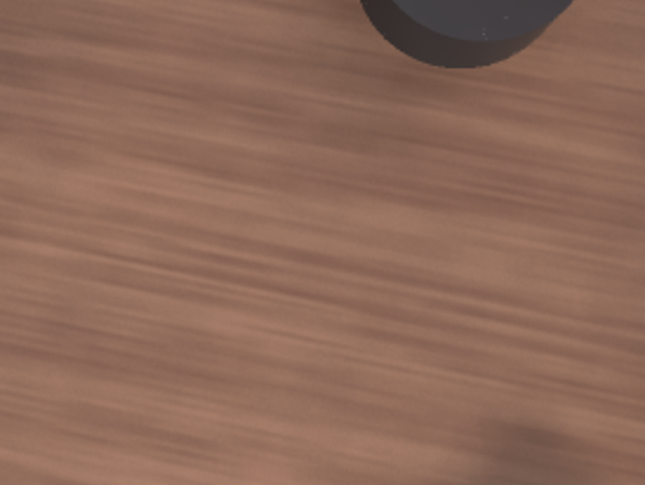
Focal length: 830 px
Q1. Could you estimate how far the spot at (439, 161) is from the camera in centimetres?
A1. 24.5 cm

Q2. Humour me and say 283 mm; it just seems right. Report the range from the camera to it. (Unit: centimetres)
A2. 24.5 cm

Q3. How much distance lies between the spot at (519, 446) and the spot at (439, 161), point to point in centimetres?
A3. 8.1 cm

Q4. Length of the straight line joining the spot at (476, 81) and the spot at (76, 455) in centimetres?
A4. 15.2 cm

